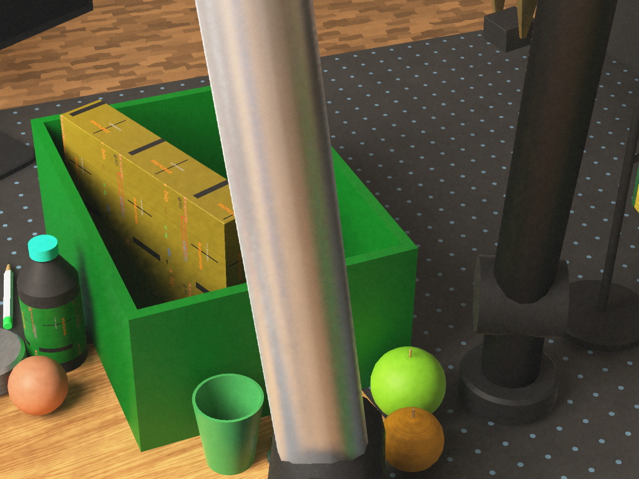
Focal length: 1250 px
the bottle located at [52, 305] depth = 50.7 in
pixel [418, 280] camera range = 58.6 in
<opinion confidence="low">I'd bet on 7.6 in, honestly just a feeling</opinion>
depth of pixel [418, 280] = 58.6 in
